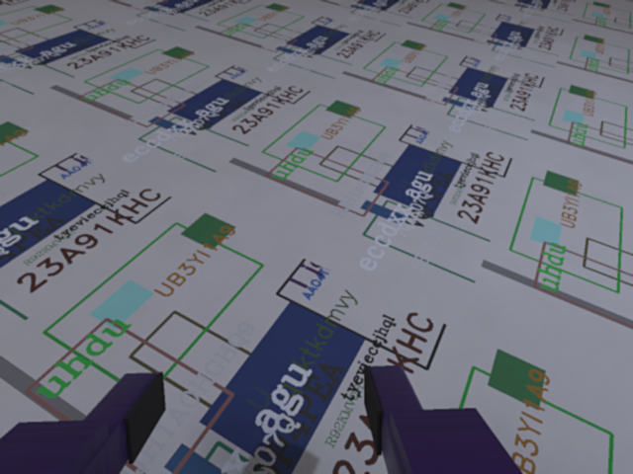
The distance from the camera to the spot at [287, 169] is 30 cm.
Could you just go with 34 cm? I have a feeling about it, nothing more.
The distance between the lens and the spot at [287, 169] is 30 cm.
